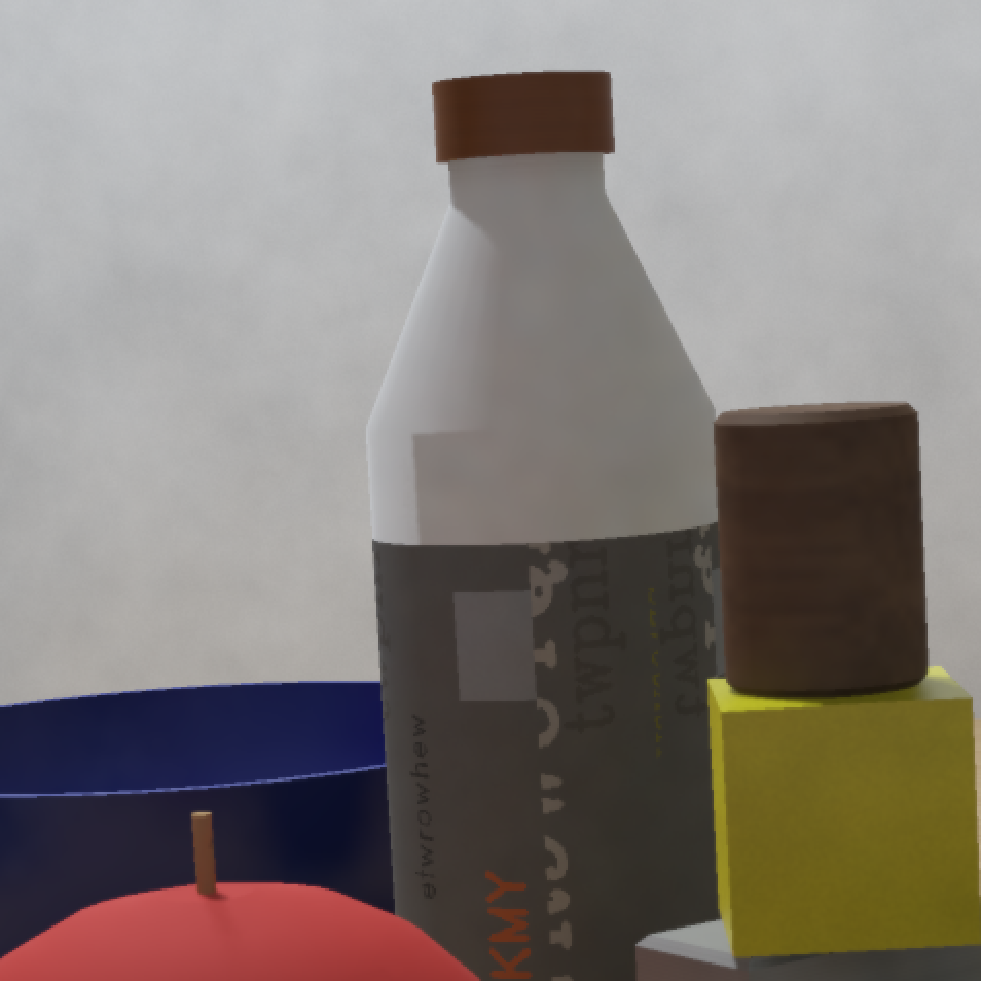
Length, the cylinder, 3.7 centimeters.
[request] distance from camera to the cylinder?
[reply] 38.9 centimeters
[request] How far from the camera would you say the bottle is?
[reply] 45.9 centimeters
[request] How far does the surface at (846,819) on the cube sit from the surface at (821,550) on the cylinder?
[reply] 3.4 centimeters
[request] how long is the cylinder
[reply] 3.7 centimeters
